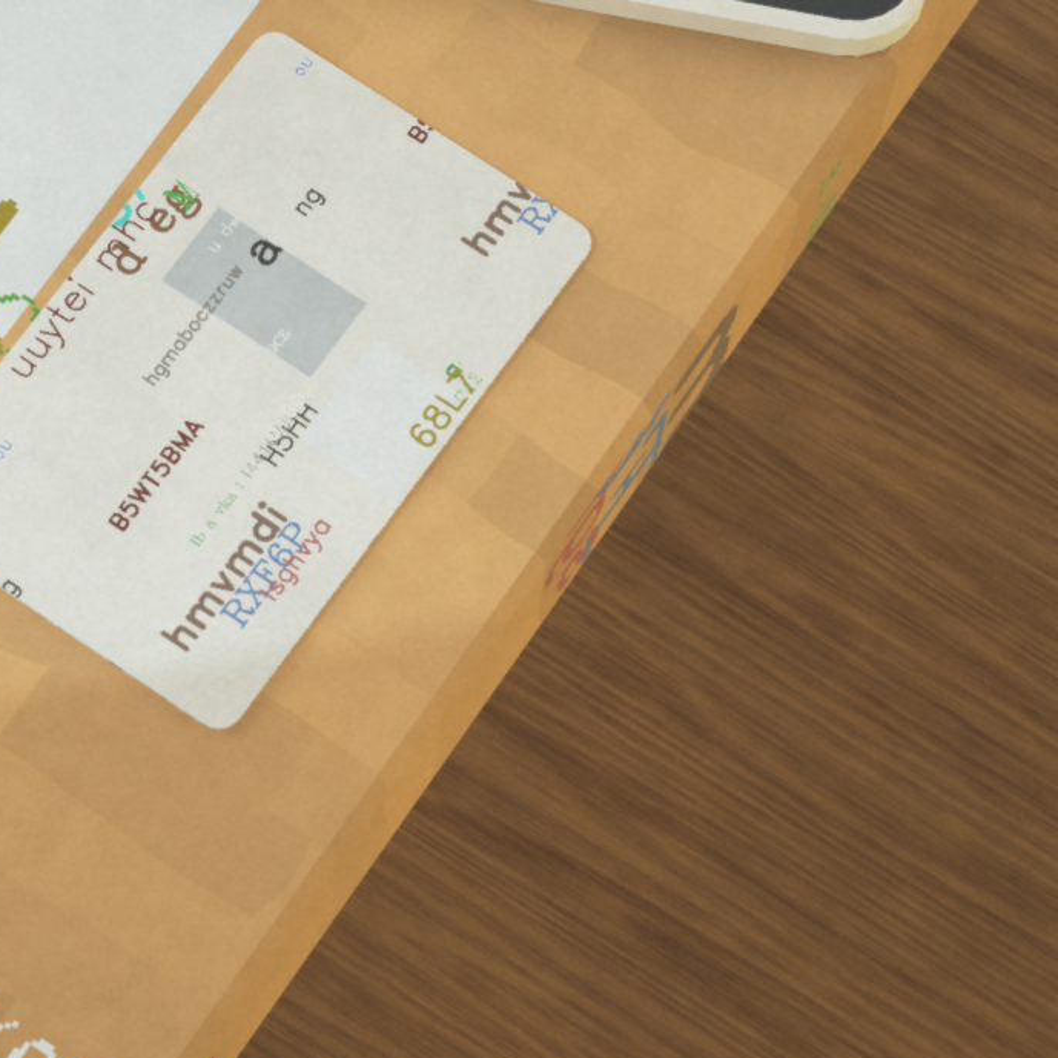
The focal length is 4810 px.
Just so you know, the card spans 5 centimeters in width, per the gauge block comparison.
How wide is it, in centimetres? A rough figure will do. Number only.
5
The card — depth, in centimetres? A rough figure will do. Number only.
59
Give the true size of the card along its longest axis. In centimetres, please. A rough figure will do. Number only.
8
